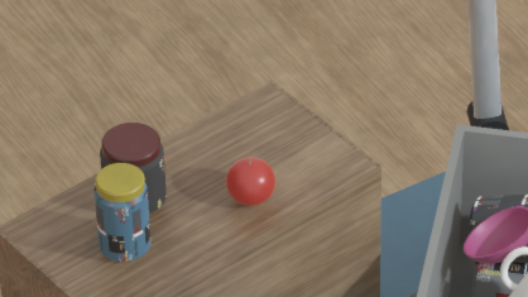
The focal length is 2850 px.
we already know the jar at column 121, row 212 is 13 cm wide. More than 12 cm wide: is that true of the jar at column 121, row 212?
Yes
